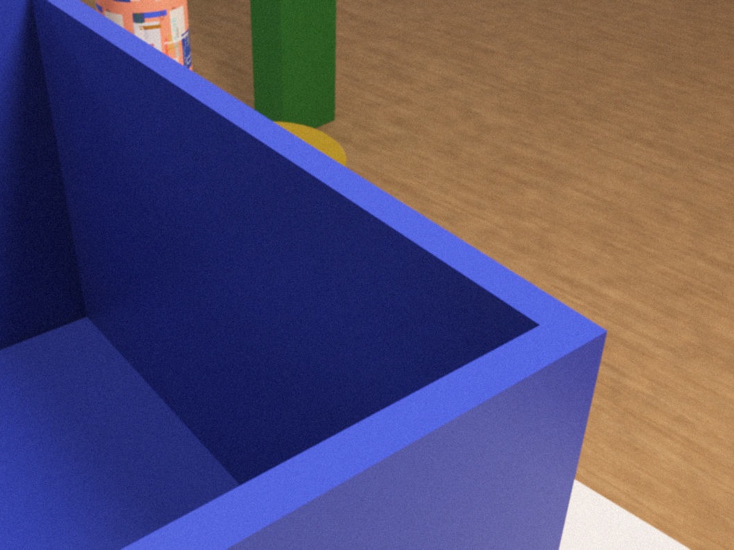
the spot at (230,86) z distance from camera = 293.3 cm
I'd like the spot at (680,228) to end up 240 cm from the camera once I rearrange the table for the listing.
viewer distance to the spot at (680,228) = 230.4 cm
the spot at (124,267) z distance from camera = 40.7 cm
